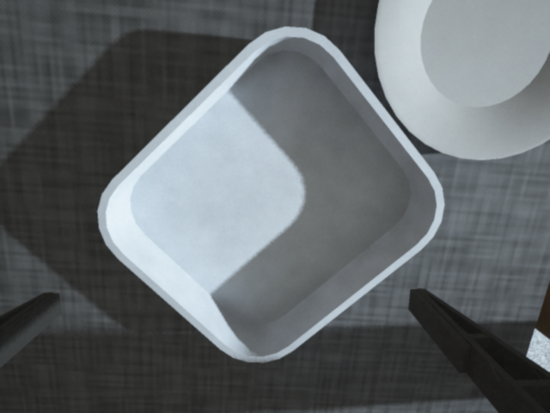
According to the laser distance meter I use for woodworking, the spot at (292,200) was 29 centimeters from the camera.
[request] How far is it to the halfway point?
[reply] It works out to 14.5 centimeters.
